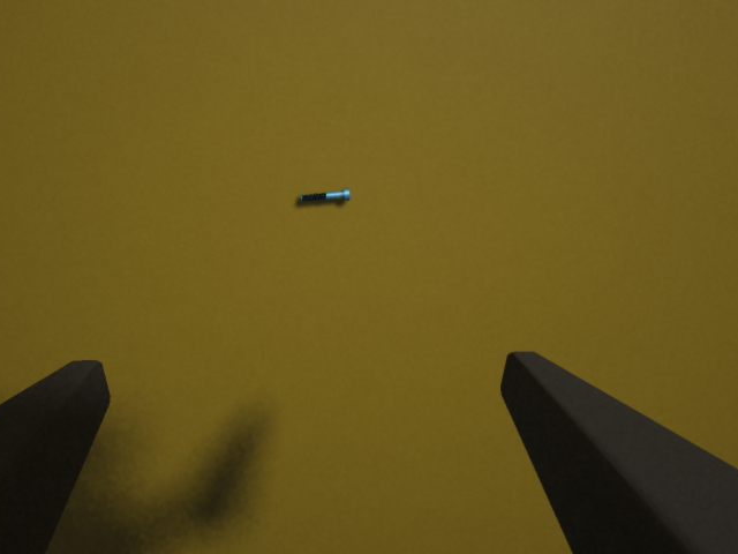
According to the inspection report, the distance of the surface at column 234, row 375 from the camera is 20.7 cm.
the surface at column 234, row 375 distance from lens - 20.7 cm
